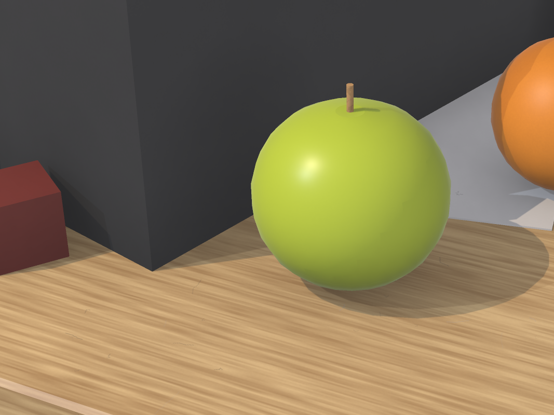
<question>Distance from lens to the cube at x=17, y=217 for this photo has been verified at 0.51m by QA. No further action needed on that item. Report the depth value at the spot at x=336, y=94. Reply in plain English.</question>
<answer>The range from the camera to the spot at x=336, y=94 is 0.566m.</answer>
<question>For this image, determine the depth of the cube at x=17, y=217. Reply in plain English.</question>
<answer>The cube at x=17, y=217 sits 0.51m from the camera.</answer>
